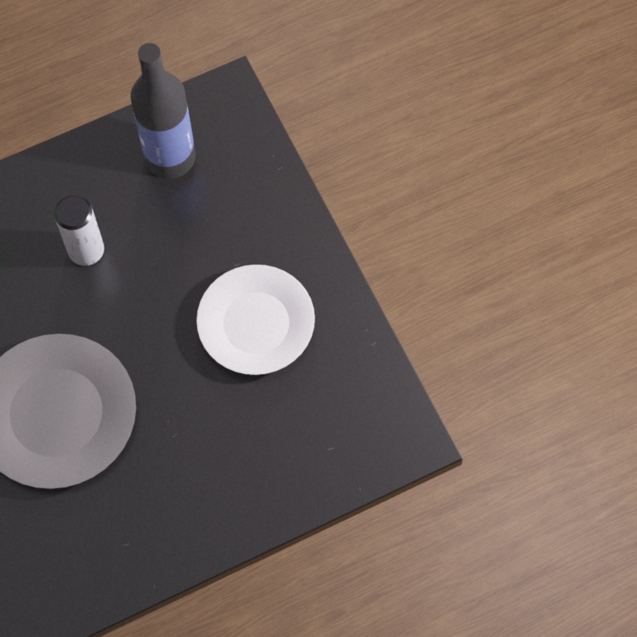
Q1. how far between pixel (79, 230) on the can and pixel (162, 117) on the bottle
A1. Somewhere around 0.2 meters.

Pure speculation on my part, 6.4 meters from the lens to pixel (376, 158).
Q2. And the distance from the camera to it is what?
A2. That's 3.3 meters.

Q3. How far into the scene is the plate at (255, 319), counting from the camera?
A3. Around 2.4 meters.

